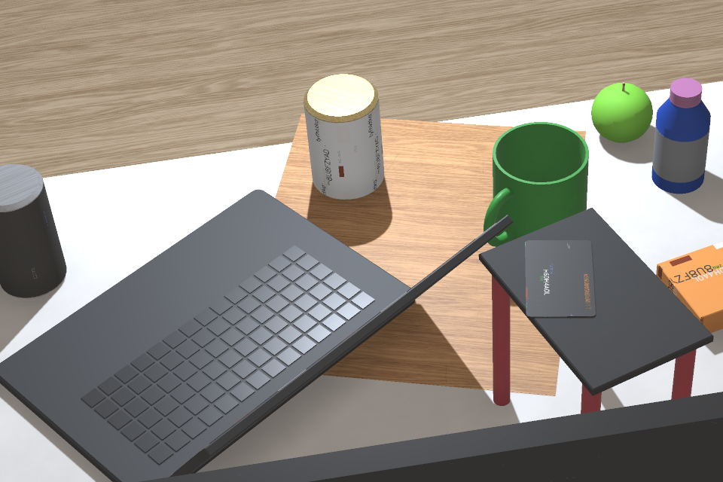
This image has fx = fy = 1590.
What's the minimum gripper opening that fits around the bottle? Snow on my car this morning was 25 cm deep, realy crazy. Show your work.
Depth ≈ 155.5 cm
Edge pixels: (655, 133), (708, 138)
Apparent size = √((708 − 655)² + (138 − 133)²) = 53 px
Actual size = depth × apparent size / focal length = 155.5 × 53 / 1590 = 5.2 cm
